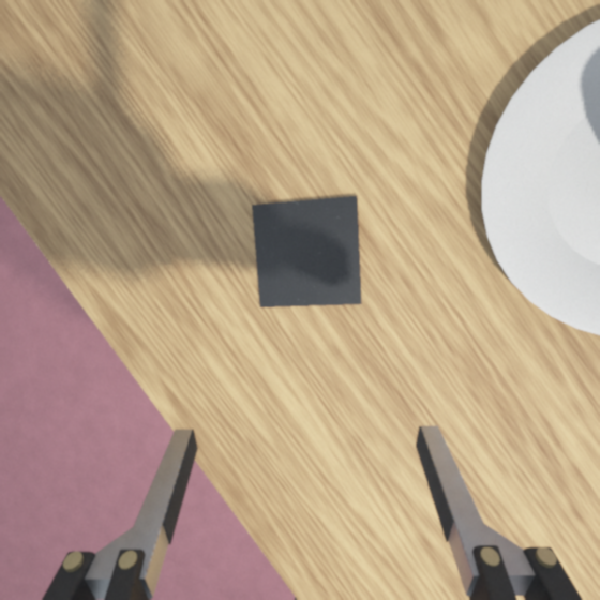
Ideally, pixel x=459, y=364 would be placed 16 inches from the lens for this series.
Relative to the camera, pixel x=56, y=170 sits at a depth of 10.7 inches.
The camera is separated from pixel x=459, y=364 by 9.5 inches.
